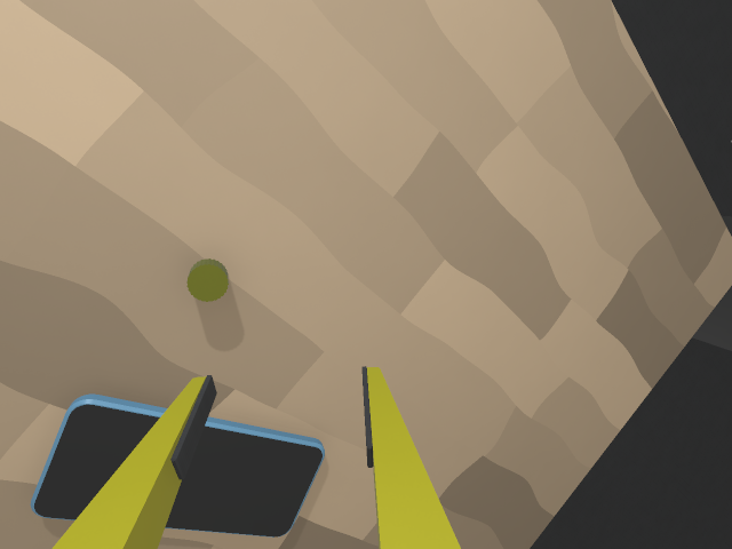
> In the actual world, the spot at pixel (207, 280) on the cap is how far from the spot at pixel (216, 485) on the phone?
approximately 12.4 cm
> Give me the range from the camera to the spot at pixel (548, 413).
approximately 32 cm
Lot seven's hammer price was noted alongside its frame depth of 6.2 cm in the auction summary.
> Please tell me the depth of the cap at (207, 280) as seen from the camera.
approximately 19.3 cm
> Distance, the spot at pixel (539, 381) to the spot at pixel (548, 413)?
approximately 3.4 cm
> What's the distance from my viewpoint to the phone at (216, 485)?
approximately 22.7 cm
